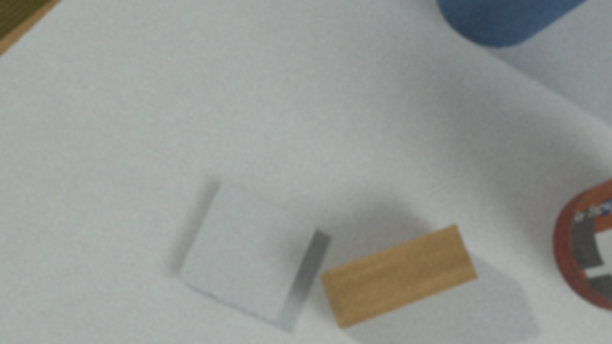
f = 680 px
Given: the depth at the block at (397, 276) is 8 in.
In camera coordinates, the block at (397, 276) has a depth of 8 in.
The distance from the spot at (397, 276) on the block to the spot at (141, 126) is 4 in.
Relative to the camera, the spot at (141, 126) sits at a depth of 9 in.
